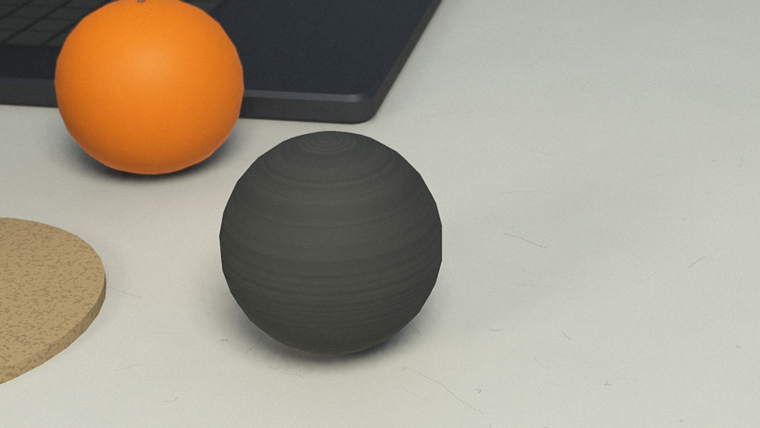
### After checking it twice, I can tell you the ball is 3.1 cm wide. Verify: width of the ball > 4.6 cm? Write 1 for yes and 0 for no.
0

